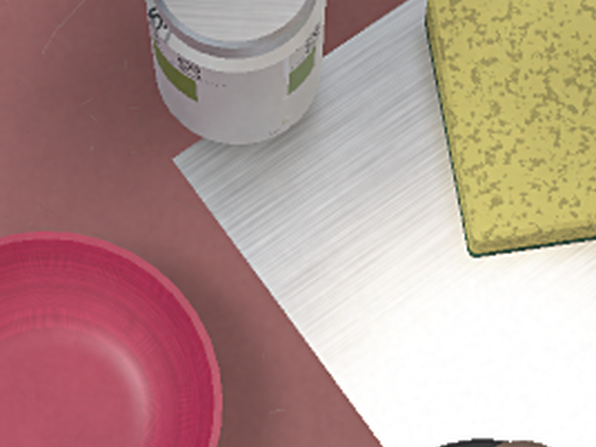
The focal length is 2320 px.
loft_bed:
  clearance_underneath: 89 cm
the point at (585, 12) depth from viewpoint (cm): 94.1
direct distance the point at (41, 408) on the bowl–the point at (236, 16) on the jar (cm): 18.1
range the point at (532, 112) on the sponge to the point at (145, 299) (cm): 17.1
